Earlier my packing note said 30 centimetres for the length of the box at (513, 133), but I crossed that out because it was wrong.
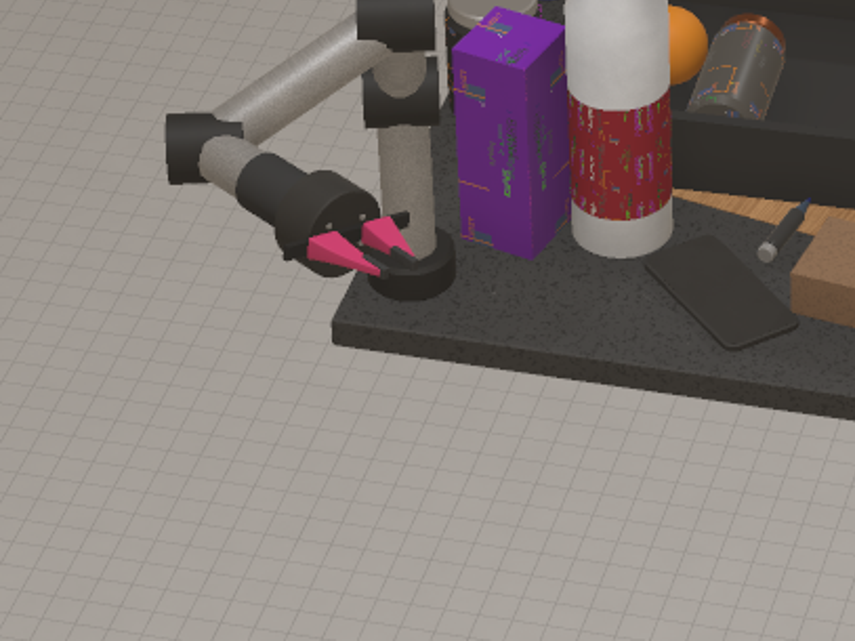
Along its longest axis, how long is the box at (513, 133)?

approx. 22 centimetres

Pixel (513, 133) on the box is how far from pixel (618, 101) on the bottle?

approx. 10 centimetres

